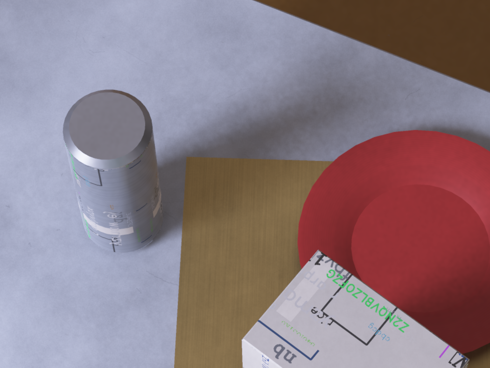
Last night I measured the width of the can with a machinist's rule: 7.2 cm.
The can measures 7.2 cm across.
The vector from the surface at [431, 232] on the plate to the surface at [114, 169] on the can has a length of 32.7 cm.
